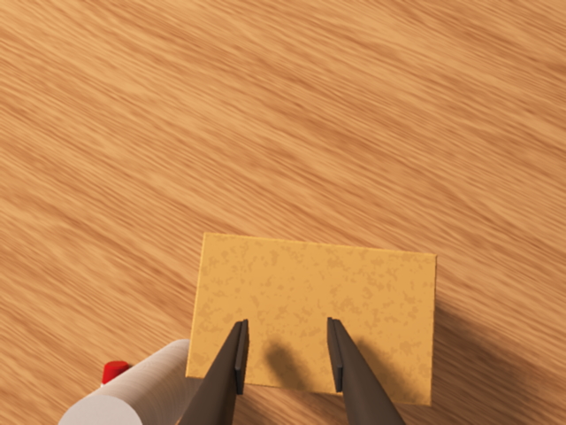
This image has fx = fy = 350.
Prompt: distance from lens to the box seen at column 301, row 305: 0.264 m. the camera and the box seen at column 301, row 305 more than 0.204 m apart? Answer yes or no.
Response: yes

